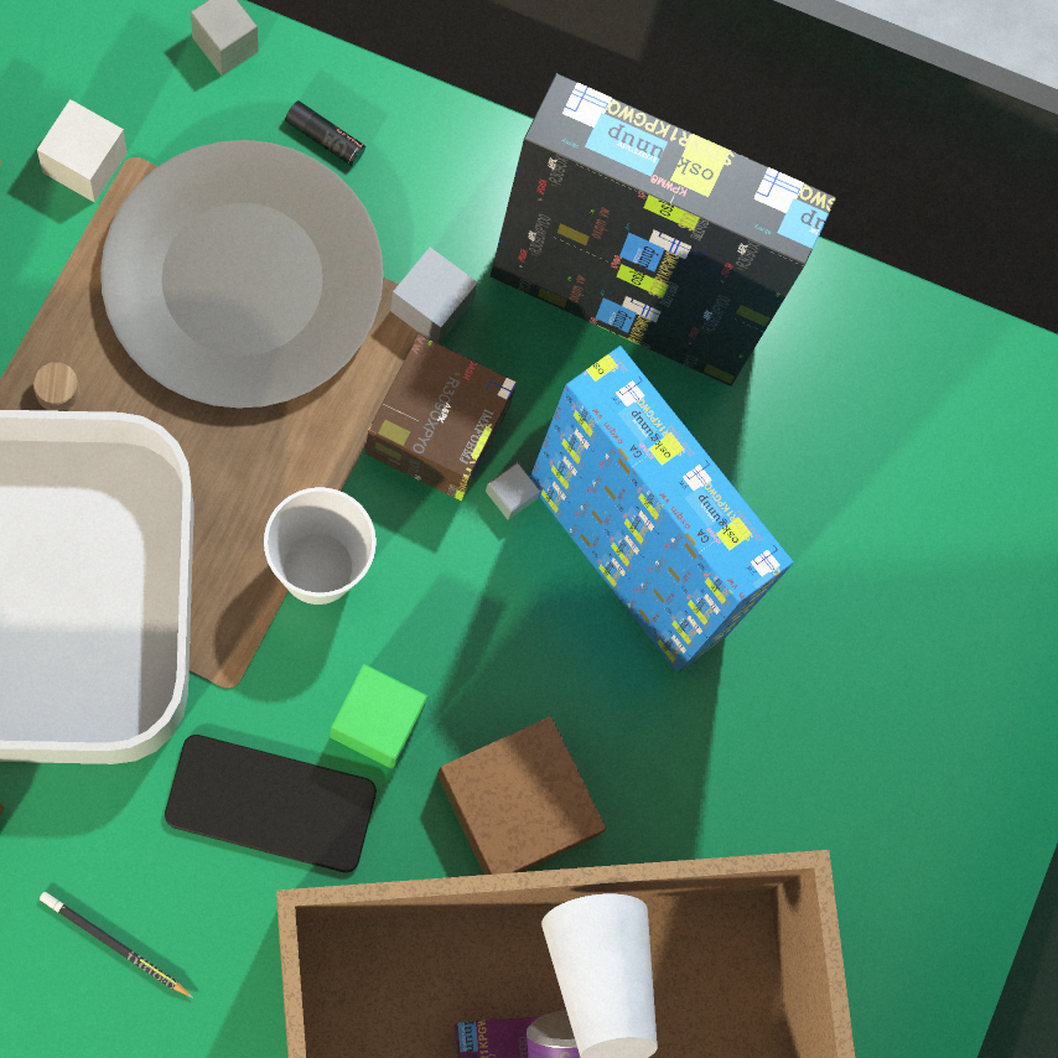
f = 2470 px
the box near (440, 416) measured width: 0.09 meters
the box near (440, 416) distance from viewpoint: 1.96 meters
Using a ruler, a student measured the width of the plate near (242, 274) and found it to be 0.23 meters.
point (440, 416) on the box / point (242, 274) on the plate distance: 0.22 meters
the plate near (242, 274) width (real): 0.23 meters
